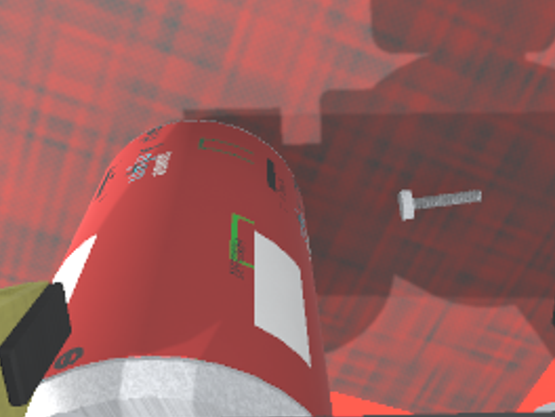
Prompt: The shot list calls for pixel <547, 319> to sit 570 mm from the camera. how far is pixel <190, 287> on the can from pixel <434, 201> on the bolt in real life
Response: 118 mm

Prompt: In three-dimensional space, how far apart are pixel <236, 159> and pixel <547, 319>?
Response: 144 mm

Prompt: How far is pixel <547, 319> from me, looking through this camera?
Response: 251 mm

